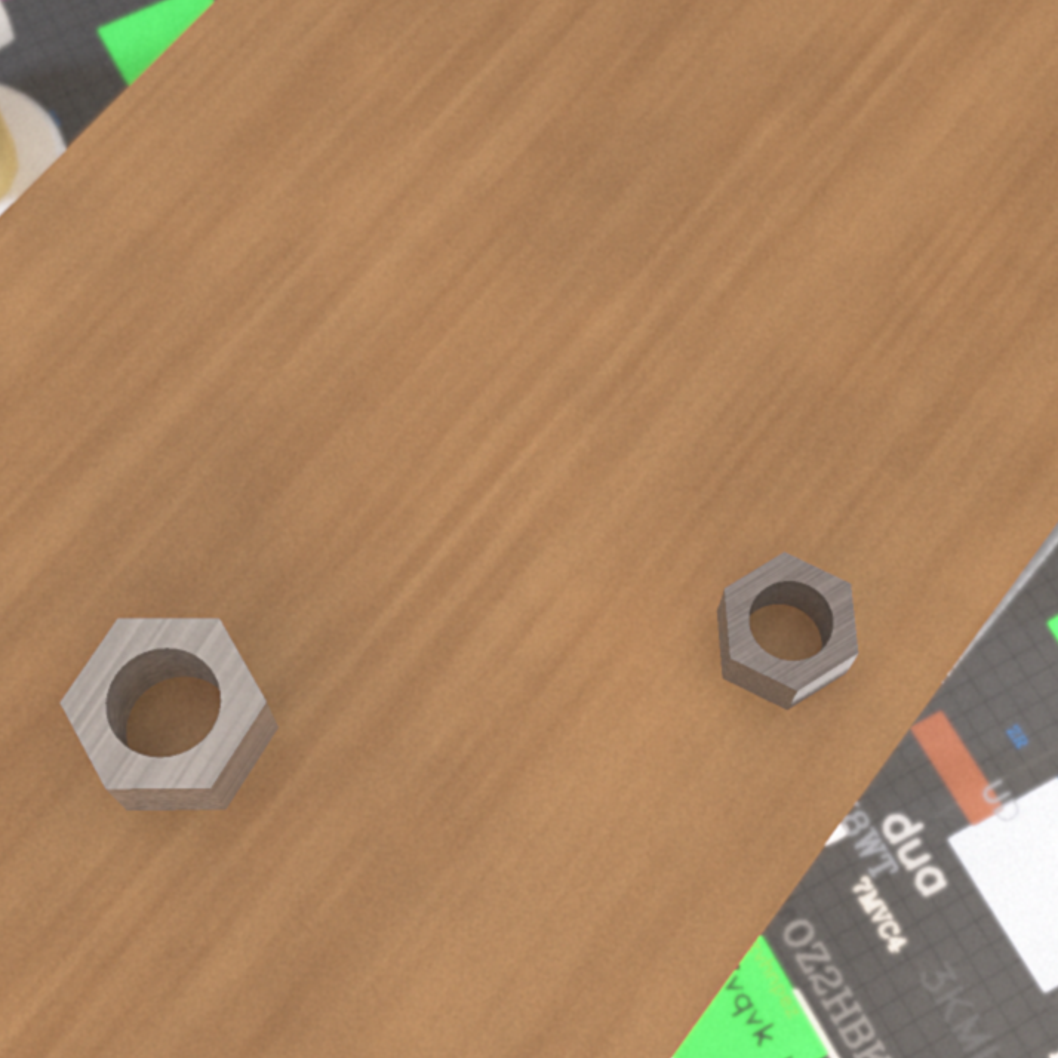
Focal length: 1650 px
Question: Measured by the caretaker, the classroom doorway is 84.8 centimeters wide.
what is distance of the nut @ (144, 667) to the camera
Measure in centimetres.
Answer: ~24.6 centimeters

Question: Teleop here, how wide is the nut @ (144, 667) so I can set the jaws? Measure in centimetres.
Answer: ~2.5 centimeters

